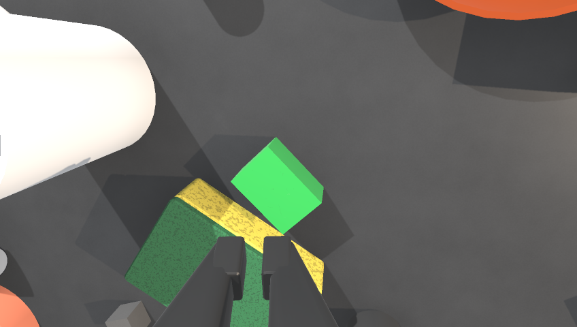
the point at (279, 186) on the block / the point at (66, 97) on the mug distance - 11 centimeters
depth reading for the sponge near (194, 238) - 21 centimeters
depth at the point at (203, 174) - 24 centimeters
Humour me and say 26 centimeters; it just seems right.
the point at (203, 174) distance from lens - 24 centimeters
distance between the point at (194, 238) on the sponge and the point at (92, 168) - 10 centimeters
